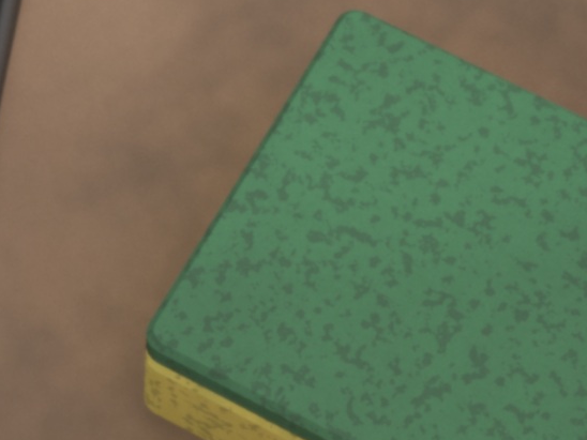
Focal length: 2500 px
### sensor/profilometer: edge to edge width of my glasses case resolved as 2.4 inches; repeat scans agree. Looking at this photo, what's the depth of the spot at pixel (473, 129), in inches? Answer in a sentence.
That's 14 inches.

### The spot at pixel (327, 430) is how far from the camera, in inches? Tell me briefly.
13.1 inches, roughly.

